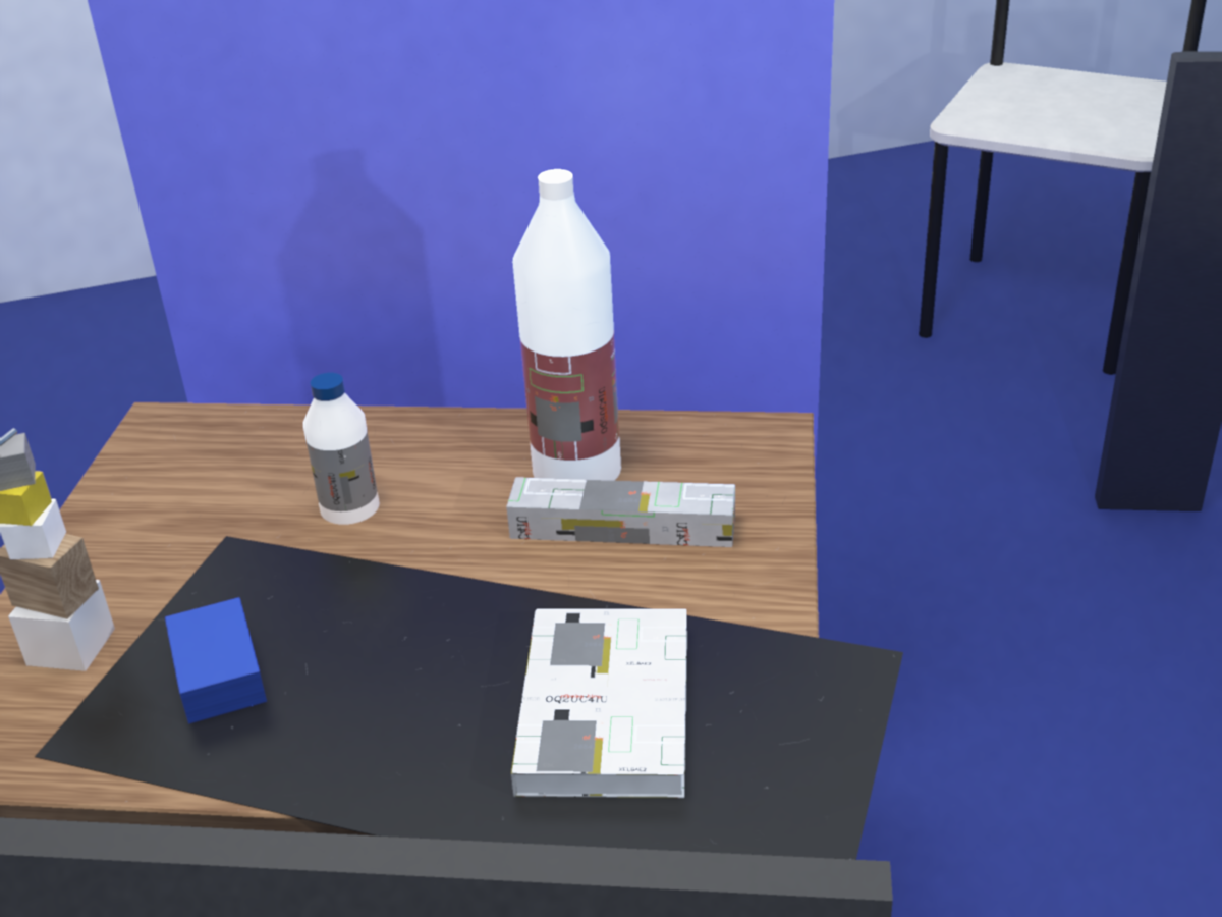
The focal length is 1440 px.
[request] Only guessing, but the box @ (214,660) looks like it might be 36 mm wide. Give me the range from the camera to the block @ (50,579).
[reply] About 1173 mm from the camera.
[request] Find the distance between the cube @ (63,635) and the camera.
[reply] Looks like 1204 mm.
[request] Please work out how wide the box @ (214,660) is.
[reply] roughly 62 mm
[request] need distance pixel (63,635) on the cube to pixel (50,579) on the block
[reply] 59 mm or so.
